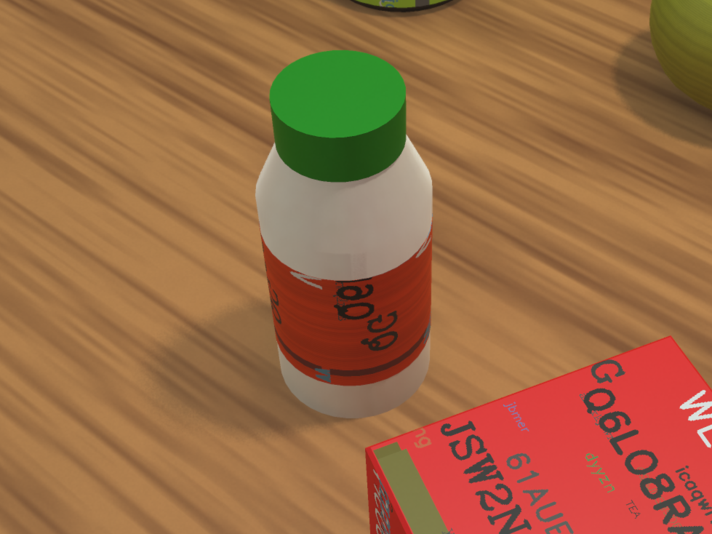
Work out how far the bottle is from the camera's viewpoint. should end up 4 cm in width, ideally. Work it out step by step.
Physical size ≈ 4.1 cm
Edges: (260, 234), (431, 234)
Size in pixels = 431 - 260 = 171 px
Focal length ≈ 1120 px
Depth = focal length × physical size / size in pixels = 1120 × 4.1 / 171 = 26.9 cm
